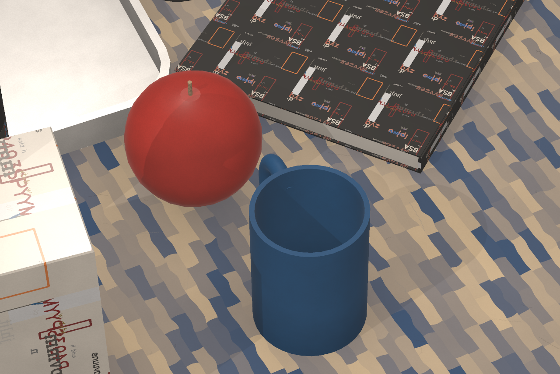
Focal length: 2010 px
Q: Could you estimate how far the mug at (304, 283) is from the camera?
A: 1088 millimeters
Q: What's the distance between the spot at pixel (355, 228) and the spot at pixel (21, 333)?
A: 214 millimeters
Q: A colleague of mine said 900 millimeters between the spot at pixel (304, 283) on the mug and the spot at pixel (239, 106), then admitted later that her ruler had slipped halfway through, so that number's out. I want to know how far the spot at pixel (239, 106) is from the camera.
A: 1175 millimeters
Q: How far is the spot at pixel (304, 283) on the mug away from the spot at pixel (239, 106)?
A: 137 millimeters
